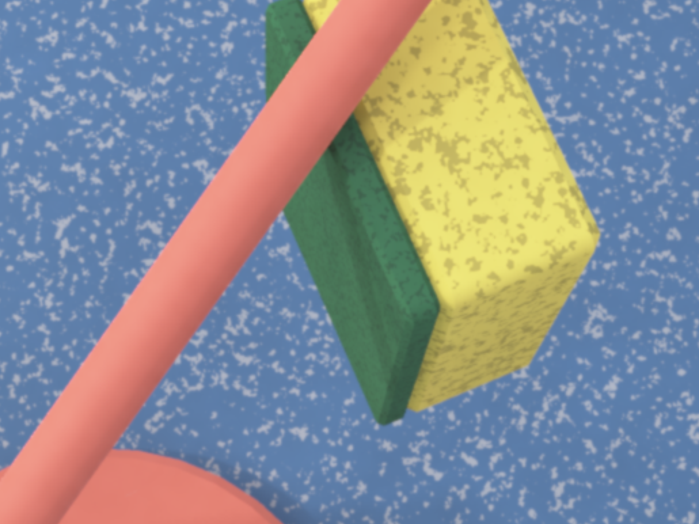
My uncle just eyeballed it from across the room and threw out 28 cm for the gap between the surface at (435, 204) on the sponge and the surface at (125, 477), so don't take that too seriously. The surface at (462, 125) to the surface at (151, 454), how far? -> ~32.2 cm.
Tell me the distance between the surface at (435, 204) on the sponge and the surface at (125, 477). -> ~32 cm.
